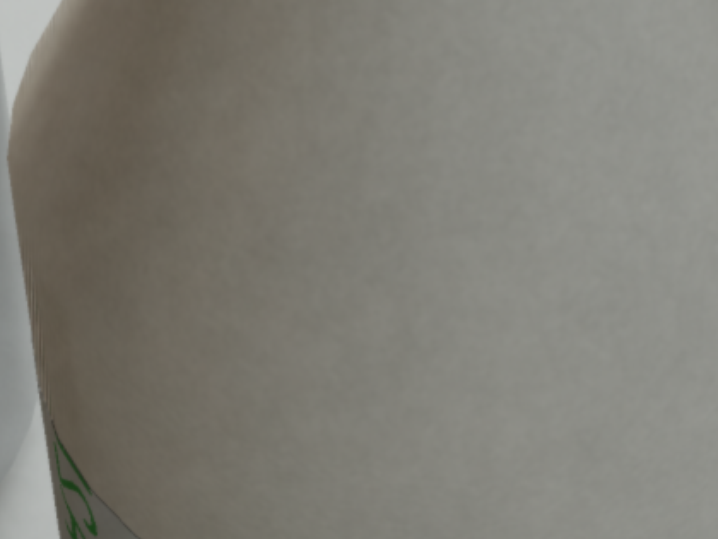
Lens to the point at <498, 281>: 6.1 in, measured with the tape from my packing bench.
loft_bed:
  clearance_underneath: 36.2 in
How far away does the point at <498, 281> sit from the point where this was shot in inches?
6.1 in
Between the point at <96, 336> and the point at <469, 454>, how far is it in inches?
1 in
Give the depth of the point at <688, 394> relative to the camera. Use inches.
6.4 in
